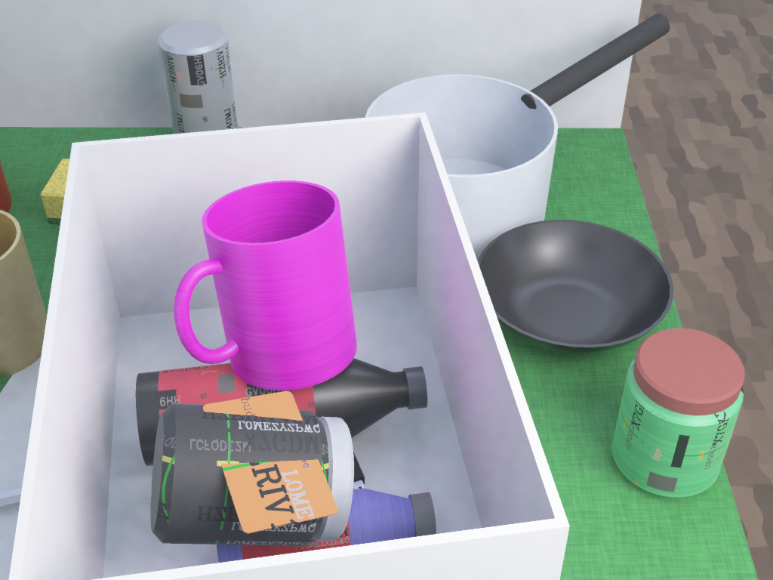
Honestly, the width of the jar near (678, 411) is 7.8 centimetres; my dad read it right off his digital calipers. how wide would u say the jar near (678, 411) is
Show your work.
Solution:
Physical size ≈ 7.8 cm (as stated)
Answer: 7.8 cm
